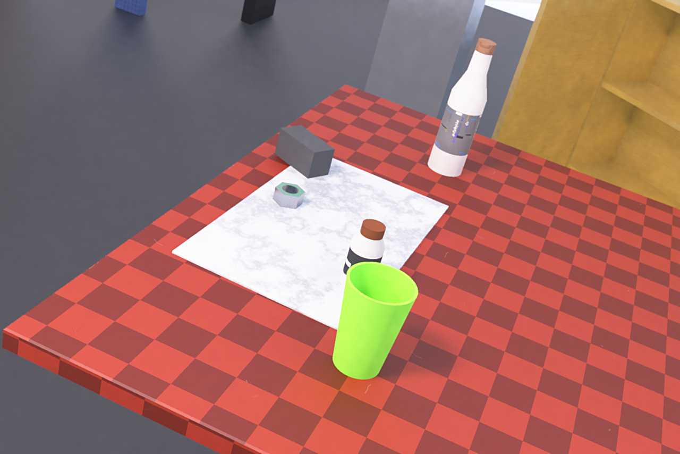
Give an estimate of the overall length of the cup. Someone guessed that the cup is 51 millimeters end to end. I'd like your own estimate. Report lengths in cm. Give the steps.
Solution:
Depth ≈ 93.9 cm
Edge pixels: (339, 369), (390, 266)
Size in the image = √((390 − 339)² + (369 − 266)²) = 115 px
Focal length ≈ 860 px
True size = depth × size in the image / focal length = 93.9 × 115 / 860 = 12.6 cm
